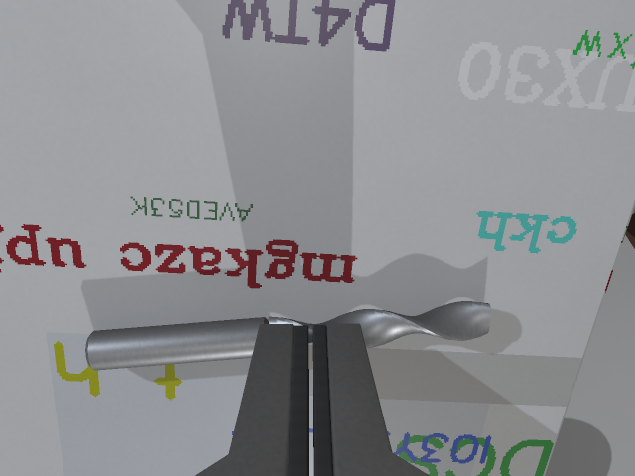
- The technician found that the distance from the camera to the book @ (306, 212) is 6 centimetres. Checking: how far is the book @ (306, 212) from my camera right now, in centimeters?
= 6
